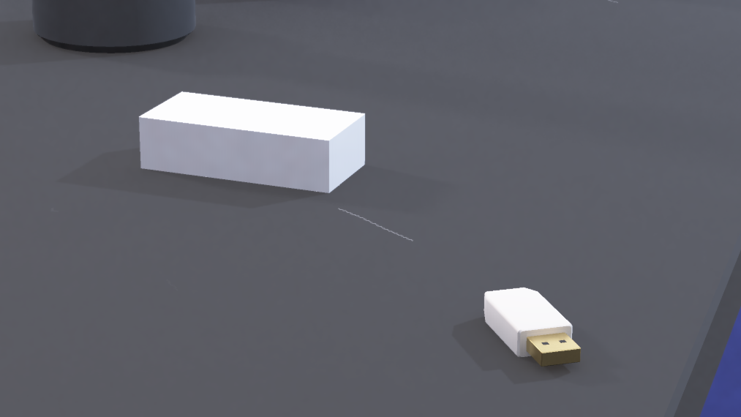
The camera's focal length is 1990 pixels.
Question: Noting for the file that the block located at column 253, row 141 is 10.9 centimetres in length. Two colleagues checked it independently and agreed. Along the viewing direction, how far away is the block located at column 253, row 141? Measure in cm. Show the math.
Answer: Real span = 10.9 cm (given)
Edge pixels: (140, 128), (364, 155)
Span in pixels = √((364 - 140)² + (155 - 128)²) = 226 px
Distance = focal length · real span / span in pixels = 1990 · 10.9 / 226 = 96.0 cm
